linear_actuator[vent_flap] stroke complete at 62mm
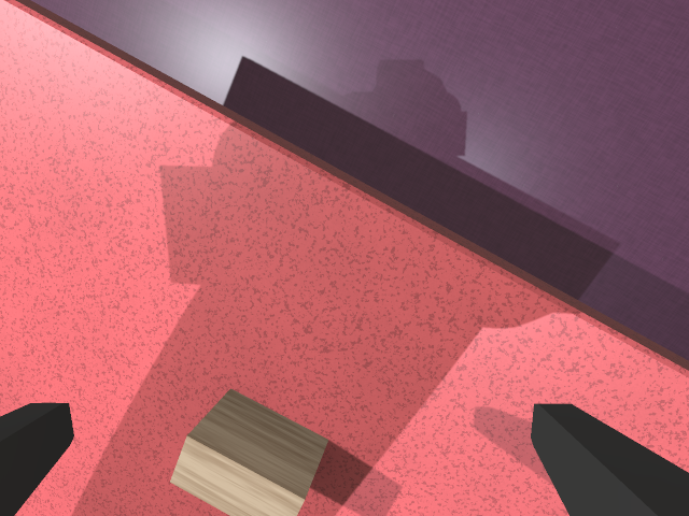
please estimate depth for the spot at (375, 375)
Approx. 179mm.
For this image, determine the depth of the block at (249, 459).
Approx. 163mm.
